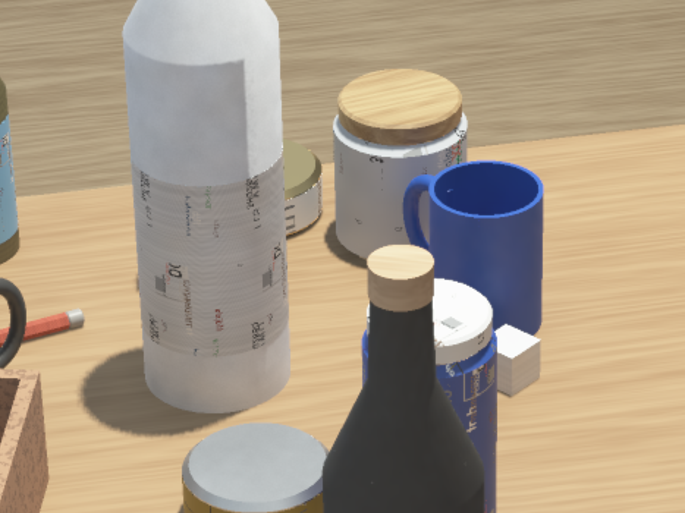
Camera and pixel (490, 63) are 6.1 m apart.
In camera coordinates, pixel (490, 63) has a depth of 6.1 m.
